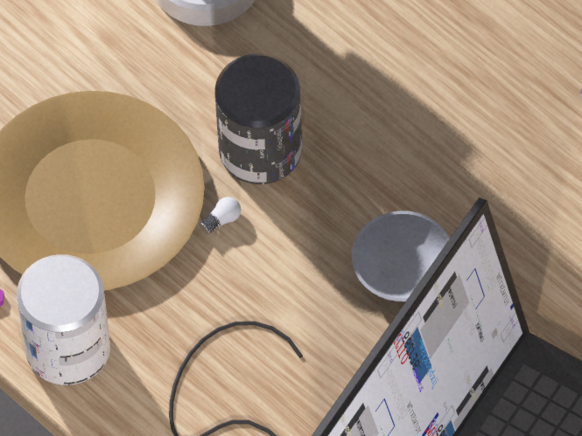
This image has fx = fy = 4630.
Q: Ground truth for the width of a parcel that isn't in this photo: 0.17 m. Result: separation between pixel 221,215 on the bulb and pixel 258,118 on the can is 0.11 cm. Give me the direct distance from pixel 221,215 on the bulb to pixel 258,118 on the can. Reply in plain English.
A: About 0.11 m, going by the photo. Is 0.11 cm a typo?
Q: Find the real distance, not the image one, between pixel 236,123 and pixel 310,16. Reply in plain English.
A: Somewhere around 0.21 m.
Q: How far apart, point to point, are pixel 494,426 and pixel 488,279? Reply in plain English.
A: Around 0.14 m.
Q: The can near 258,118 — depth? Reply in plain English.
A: Depth: 3.99 m.
